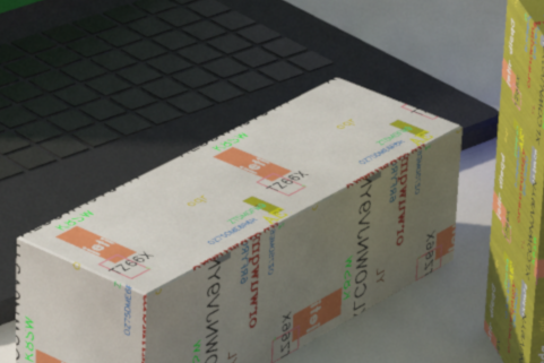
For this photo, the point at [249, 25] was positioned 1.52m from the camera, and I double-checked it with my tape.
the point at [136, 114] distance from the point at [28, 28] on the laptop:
0.08m
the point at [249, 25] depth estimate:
1.52m
